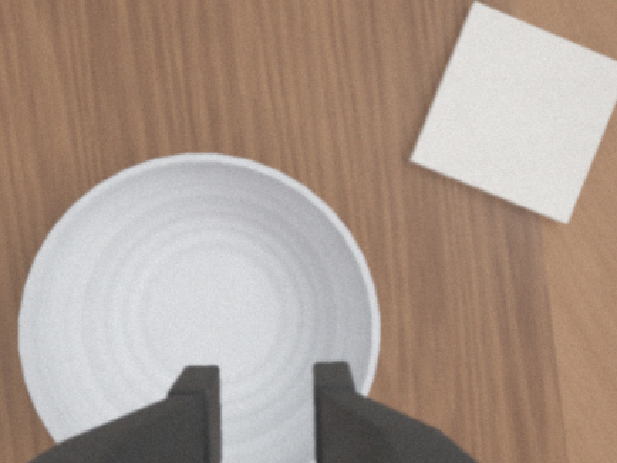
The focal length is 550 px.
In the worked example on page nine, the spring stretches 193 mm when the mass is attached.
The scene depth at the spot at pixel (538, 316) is 286 mm.
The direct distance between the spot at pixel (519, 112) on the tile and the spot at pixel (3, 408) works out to 299 mm.
